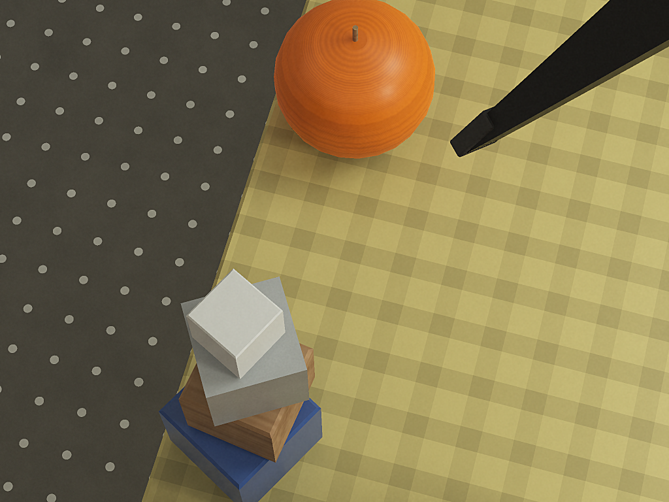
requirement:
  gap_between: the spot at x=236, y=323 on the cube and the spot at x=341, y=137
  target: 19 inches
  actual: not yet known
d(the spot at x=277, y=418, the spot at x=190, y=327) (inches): 2.5
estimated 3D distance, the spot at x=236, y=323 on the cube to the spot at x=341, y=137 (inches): 6.8
